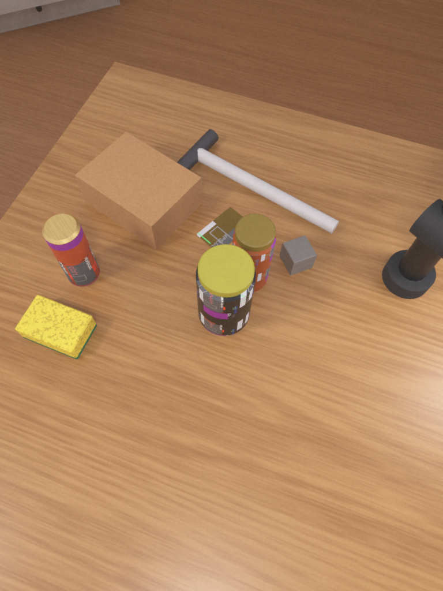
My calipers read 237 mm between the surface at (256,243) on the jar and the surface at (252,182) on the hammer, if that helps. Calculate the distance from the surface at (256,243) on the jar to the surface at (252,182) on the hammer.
237 mm.

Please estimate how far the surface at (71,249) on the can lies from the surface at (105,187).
~154 mm.

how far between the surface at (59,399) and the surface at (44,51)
~1922 mm.

